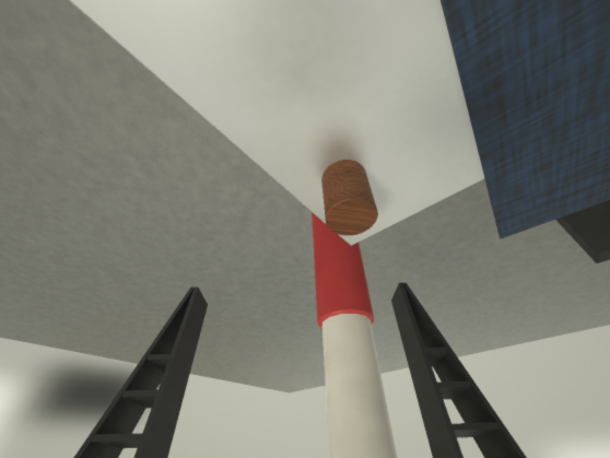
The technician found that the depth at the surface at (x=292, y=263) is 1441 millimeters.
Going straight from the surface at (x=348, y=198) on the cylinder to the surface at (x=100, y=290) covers 1994 millimeters.
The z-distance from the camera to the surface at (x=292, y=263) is 1441 millimeters.
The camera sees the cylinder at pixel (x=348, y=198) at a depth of 138 millimeters.
